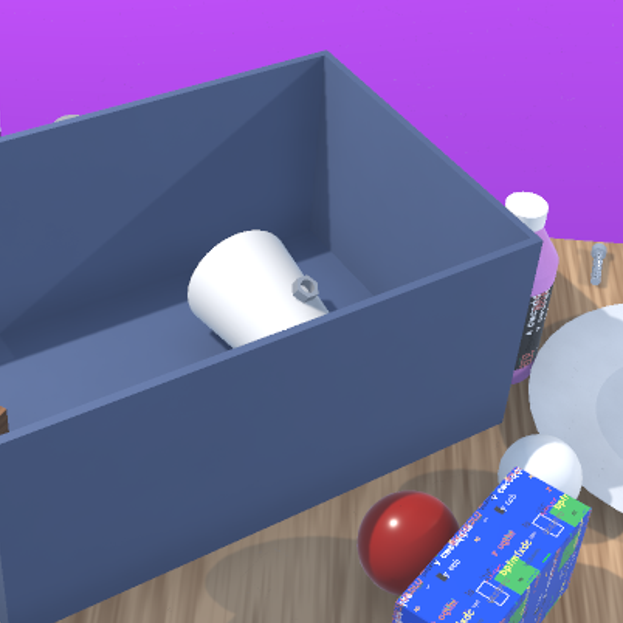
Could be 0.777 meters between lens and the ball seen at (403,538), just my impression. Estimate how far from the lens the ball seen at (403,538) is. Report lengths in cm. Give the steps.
Actual size ~ 6.1 cm
Endpoints: (367, 572), (433, 498)
Size in the image = sqrt((433 - 367)**2 + (572 - 498)**2) = 99 px
Focal length ~ 1410 px
Depth = focal length * actual size / size in the image = 1410 * 6.1 / 99 = 86.9 cm
